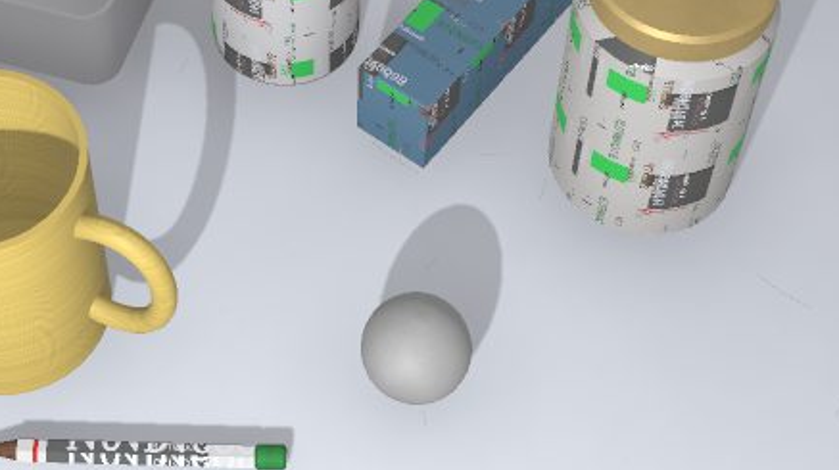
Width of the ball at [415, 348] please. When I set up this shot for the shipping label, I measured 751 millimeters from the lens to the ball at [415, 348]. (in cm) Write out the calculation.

Distance from the camera ≈ 75.1 cm (from the question)
Edge pixels: (361, 348), (471, 348)
Size in the image = 471 - 361 = 110 px
Focal length ≈ 1870 px
Actual size = distance from the camera · size in the image / focal length = 75.1 · 110 / 1870 = 4.4 cm
